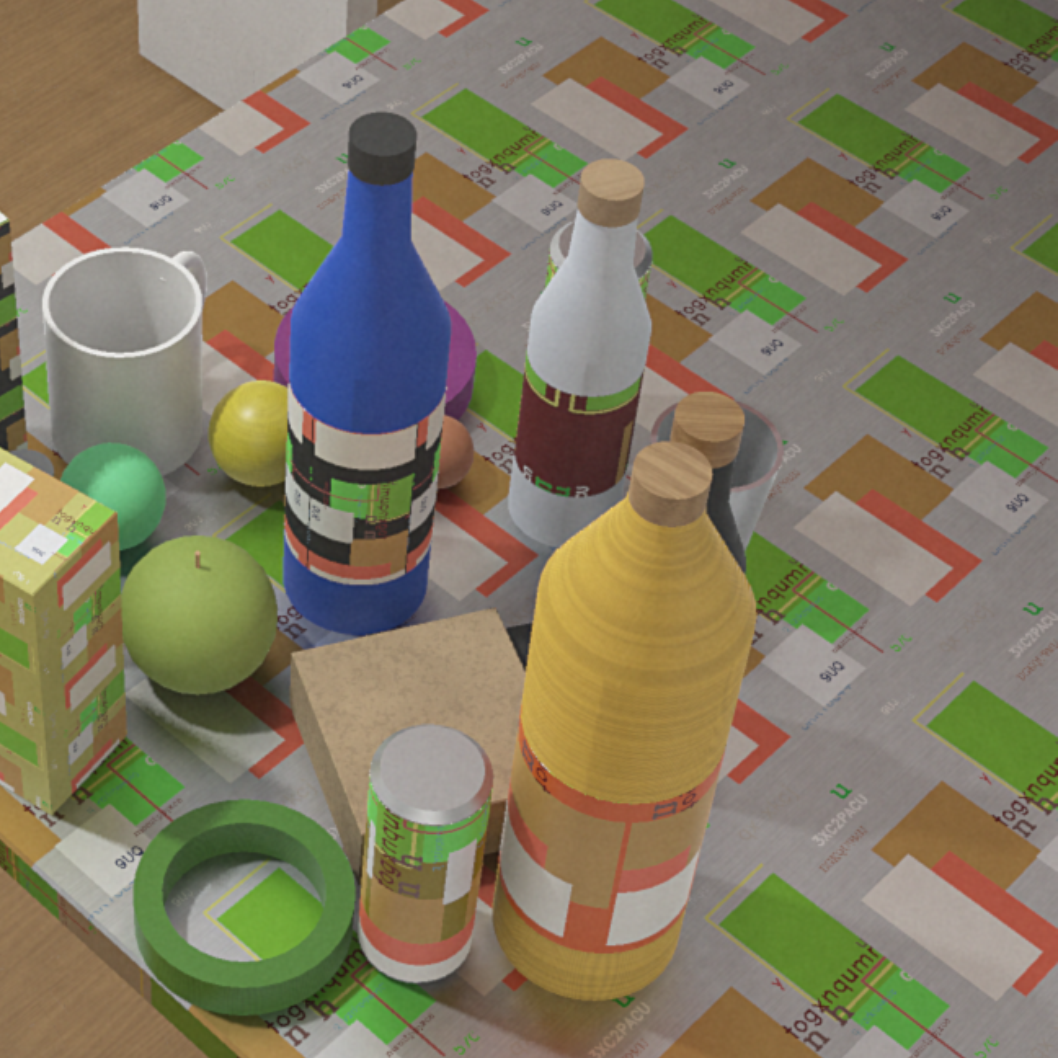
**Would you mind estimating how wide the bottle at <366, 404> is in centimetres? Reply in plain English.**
7.4 cm or so.

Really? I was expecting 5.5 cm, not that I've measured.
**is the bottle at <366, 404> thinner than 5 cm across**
no

